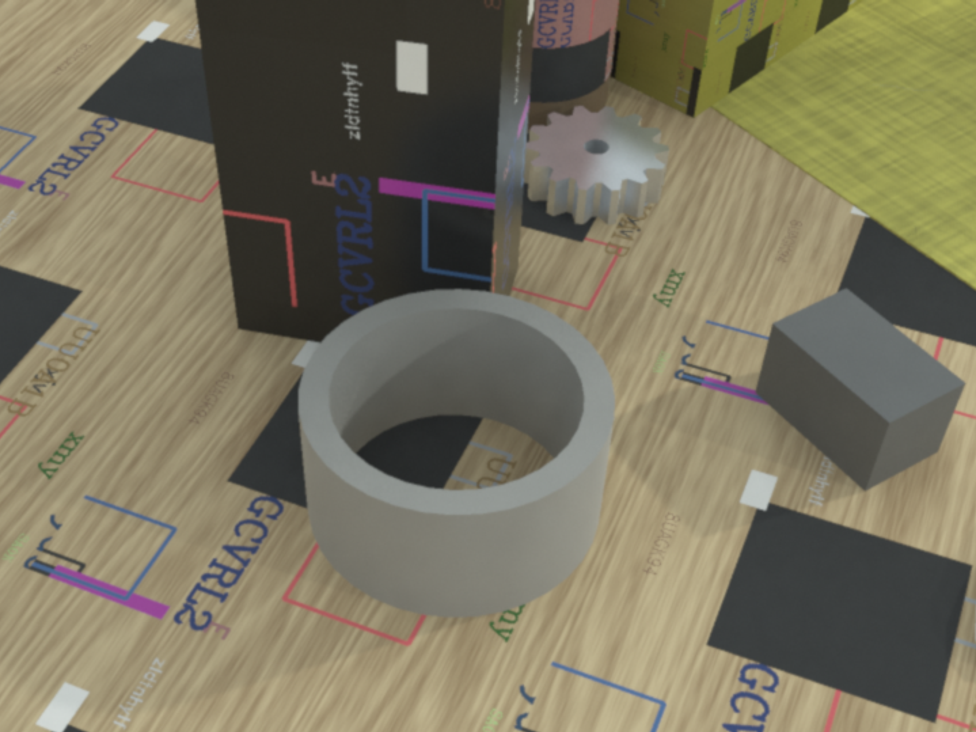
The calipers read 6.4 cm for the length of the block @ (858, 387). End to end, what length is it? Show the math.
Real size ≈ 6.4 cm (as stated)
Answer: 6.4 cm
